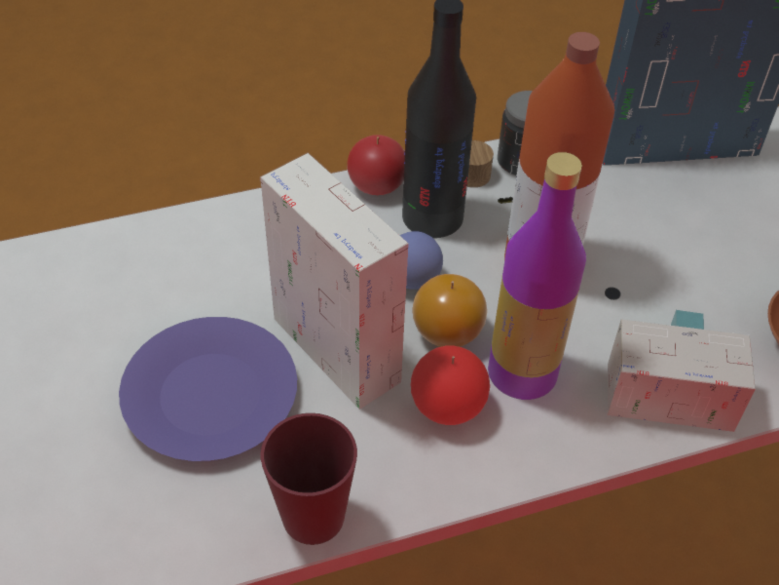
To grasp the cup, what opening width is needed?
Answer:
82 mm.
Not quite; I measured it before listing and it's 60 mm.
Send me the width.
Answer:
60 mm.
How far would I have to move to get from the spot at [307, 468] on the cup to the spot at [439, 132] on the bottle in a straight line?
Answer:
285 mm.
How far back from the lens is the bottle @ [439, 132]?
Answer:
821 mm.
